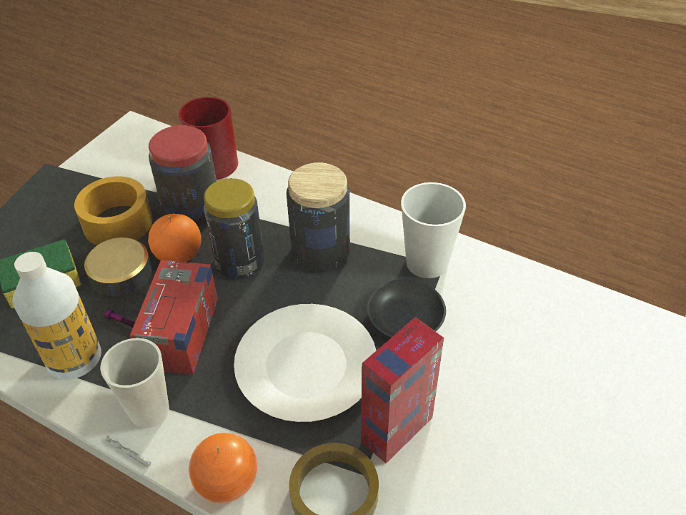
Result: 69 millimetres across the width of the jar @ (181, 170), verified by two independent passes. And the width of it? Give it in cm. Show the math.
True size = 6.9 cm (given)
Answer: 6.9 cm
